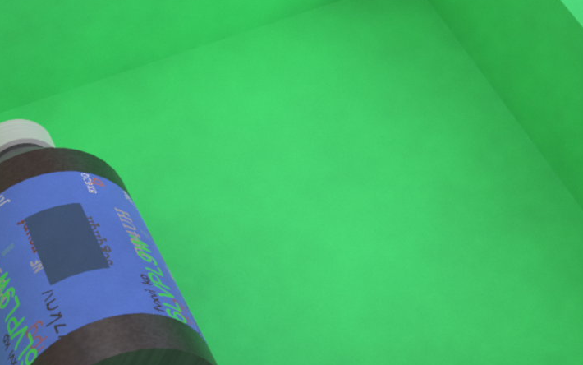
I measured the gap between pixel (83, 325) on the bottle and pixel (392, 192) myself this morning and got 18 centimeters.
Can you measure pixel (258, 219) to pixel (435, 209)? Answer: roughly 6.9 centimeters
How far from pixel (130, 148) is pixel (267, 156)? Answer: roughly 5.5 centimeters
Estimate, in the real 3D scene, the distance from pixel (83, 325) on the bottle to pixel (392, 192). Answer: 18 centimeters
